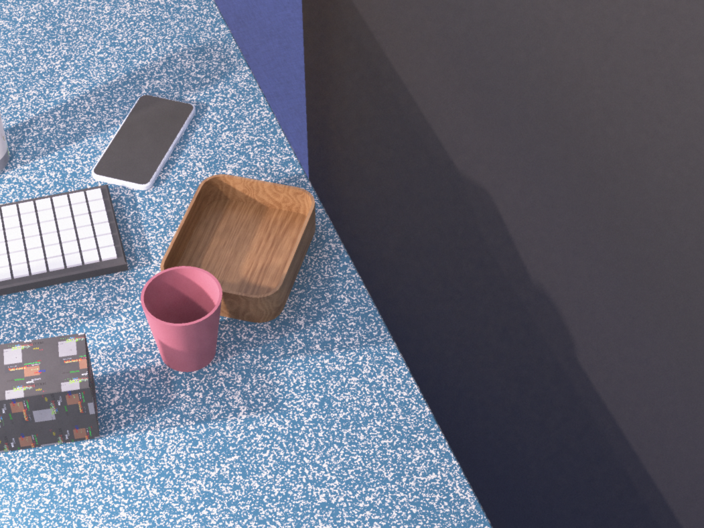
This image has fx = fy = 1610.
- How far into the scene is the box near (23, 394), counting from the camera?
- Approximately 1.52 m.
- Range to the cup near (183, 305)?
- Approximately 1.66 m.
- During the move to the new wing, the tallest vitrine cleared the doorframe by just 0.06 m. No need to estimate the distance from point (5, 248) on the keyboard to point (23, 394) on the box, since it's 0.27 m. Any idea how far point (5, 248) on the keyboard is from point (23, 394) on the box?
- 0.27 m.
